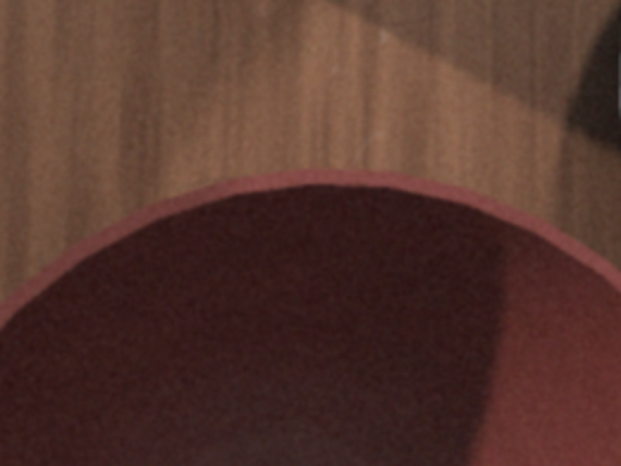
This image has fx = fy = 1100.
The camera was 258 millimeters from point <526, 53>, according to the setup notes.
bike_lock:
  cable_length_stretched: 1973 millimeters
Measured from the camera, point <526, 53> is 258 millimeters away.
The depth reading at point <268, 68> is 243 millimeters.
